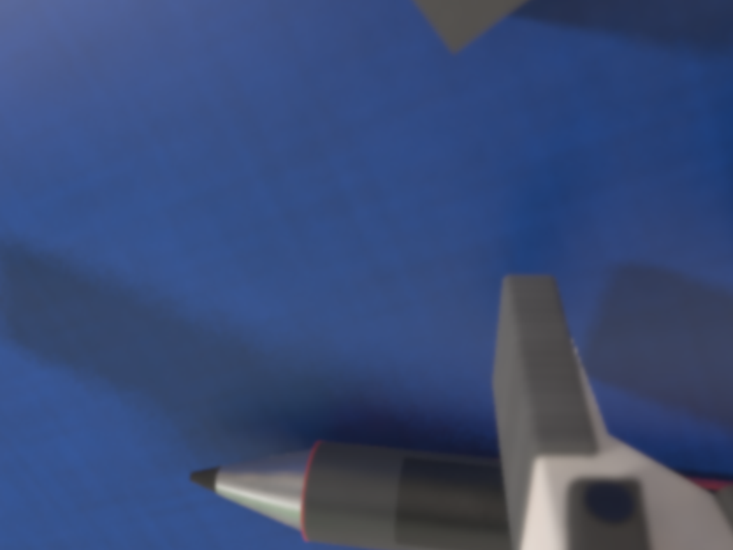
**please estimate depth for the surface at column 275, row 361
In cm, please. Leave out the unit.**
13

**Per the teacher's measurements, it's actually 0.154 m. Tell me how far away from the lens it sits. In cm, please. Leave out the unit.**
15.4

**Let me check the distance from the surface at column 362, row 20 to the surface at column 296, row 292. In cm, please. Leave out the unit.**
5.1

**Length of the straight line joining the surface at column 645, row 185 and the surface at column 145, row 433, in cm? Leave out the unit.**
11.5

